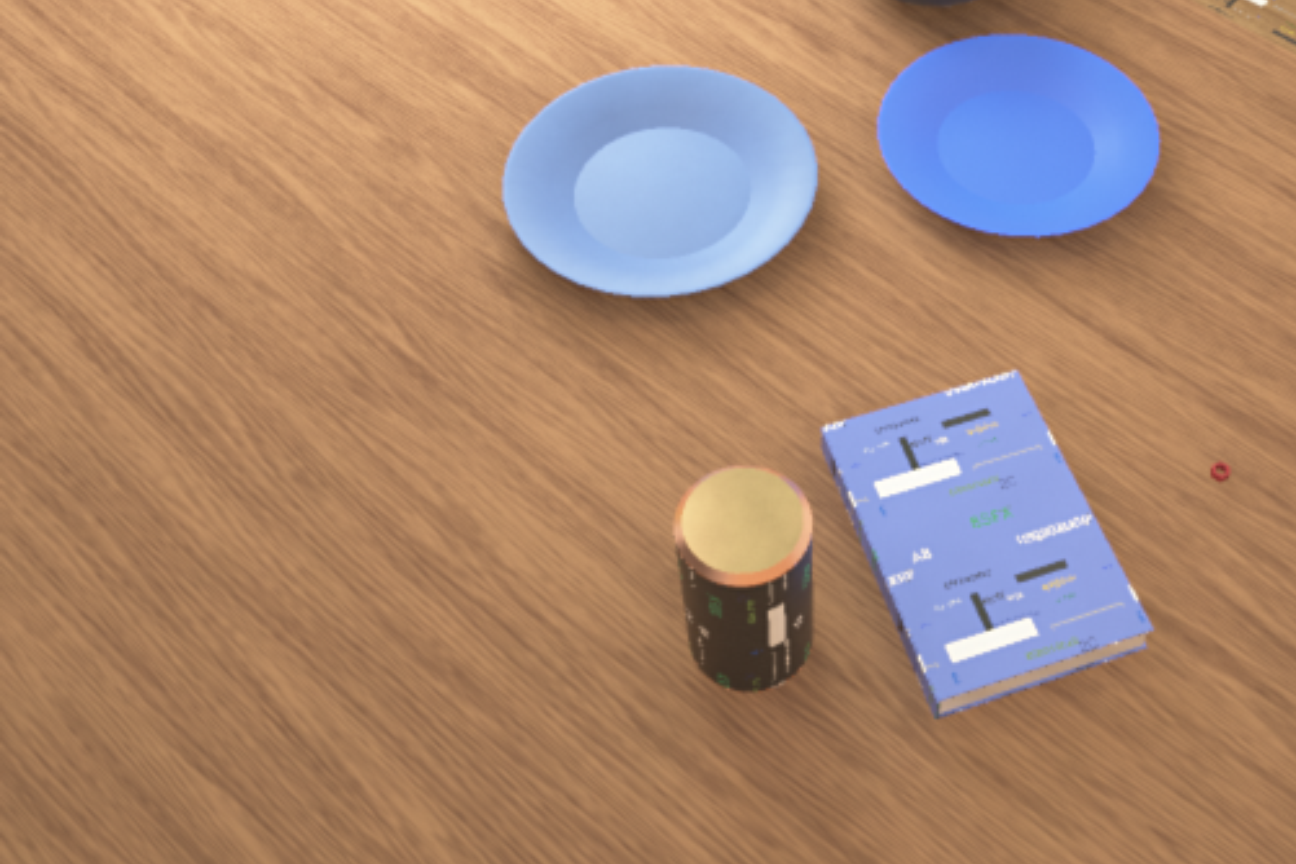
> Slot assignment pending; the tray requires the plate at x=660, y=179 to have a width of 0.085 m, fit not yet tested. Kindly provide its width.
about 0.2 m
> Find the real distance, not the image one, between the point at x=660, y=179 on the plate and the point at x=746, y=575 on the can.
about 0.383 m
